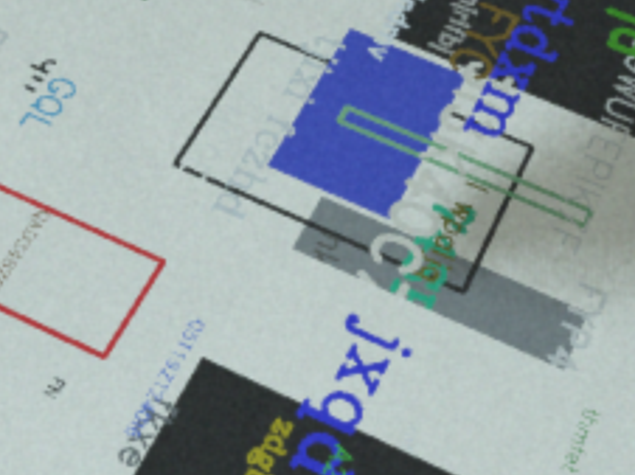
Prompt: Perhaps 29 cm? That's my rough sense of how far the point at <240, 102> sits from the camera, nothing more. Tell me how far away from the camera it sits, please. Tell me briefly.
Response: About 30.7 cm.

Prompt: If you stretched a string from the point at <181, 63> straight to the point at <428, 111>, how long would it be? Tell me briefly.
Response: approx 6.4 cm

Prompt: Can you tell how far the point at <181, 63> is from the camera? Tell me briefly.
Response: About 31.2 cm.

